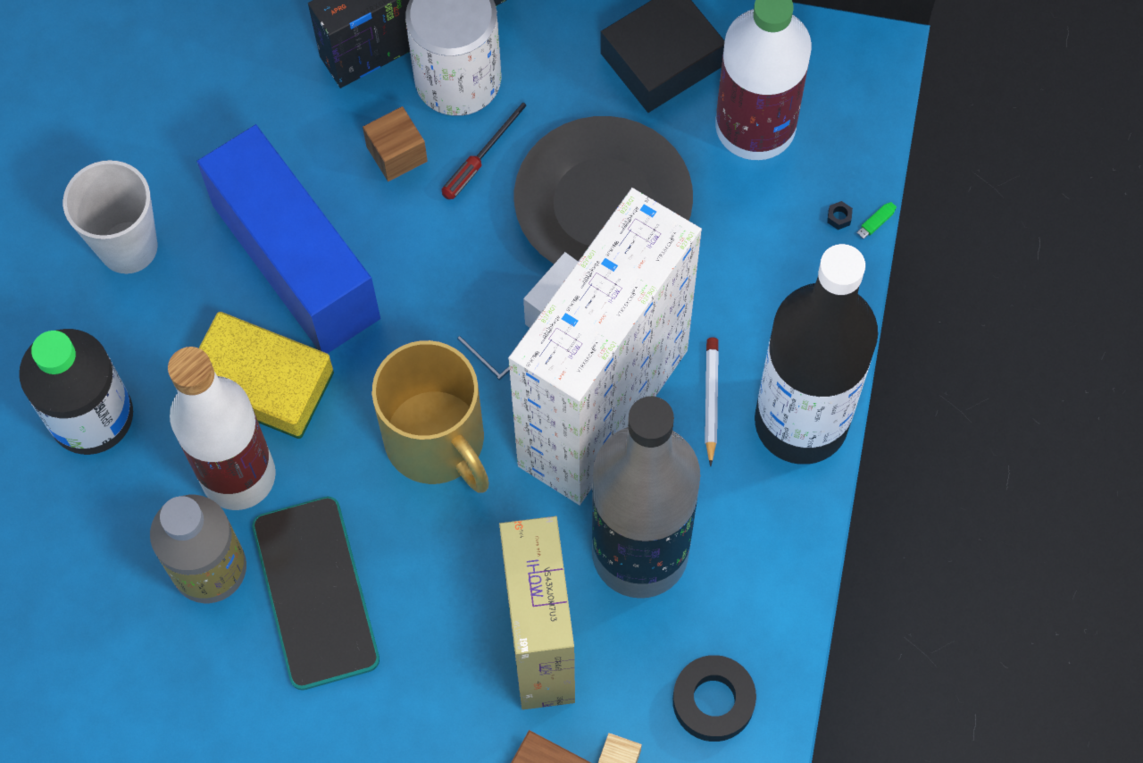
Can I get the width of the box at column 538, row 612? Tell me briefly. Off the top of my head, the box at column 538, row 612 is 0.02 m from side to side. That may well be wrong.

The true width of the box at column 538, row 612 is 0.04 m.

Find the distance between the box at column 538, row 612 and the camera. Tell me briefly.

The distance from the camera to the box at column 538, row 612 is 1.53 m.

